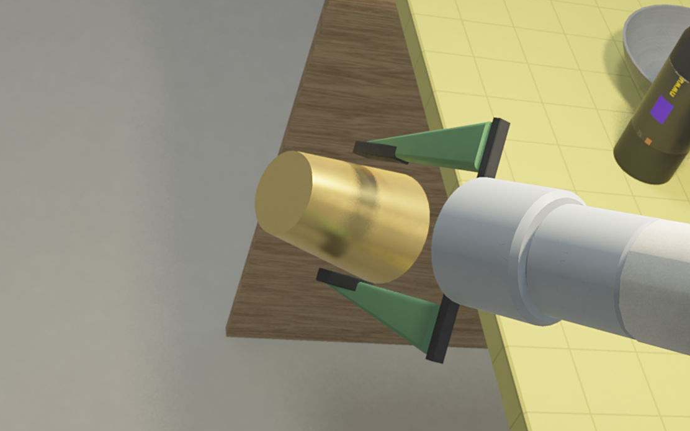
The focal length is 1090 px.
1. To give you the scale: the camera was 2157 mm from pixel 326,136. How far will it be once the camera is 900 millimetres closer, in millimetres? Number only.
1257
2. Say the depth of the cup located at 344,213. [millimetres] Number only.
871
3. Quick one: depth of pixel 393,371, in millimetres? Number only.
2674
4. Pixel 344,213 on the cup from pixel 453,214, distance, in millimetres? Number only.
134
